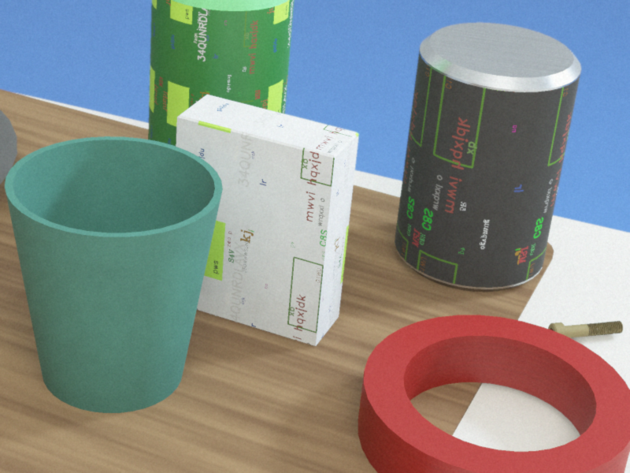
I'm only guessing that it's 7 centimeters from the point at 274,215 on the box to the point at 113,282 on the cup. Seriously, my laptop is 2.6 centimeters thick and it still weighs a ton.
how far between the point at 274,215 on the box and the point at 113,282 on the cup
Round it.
about 9 centimeters
